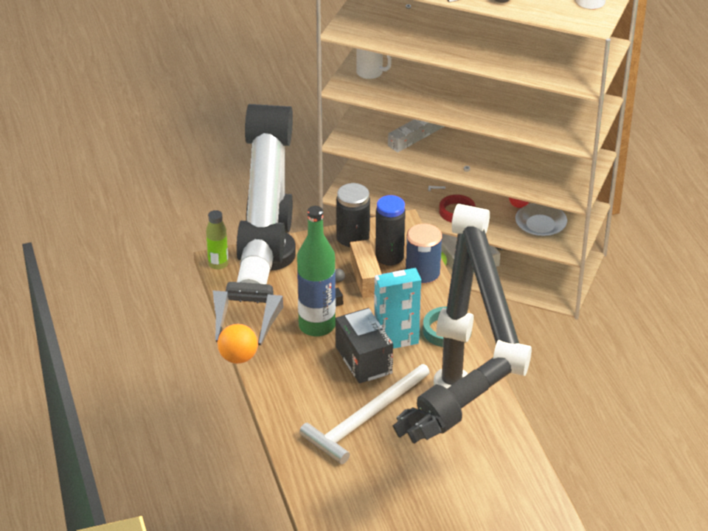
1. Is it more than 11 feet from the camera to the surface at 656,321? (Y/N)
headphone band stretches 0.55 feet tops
Y
